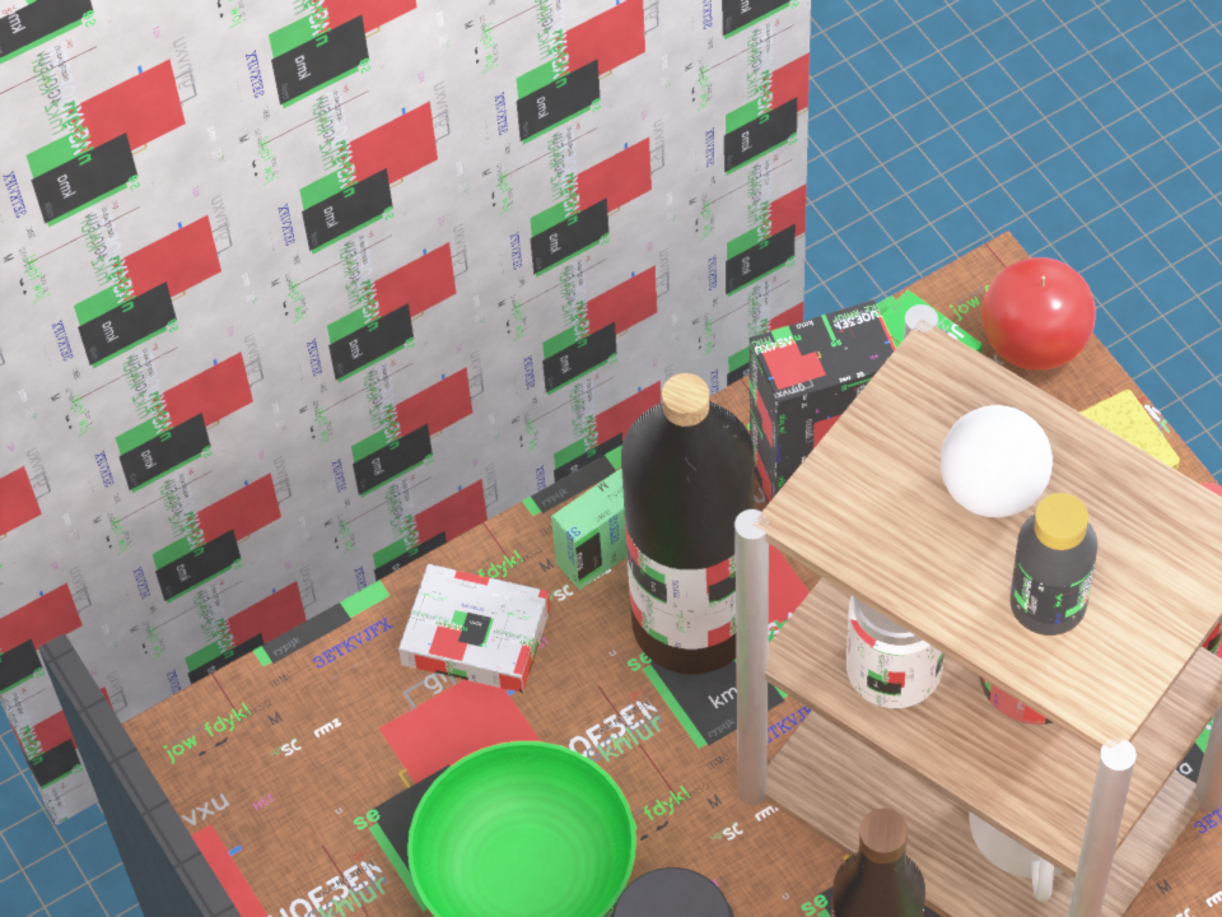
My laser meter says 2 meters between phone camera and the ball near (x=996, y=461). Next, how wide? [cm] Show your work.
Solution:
Depth ~ 200.0 cm, as given
Opposite edges: (941, 461), (1050, 461)
Size in pixels = 1050 - 941 = 109 px
Focal length ~ 3420 px
True size = depth * size in pixels / focal length = 200.0 * 109 / 3420 = 6.4 cm
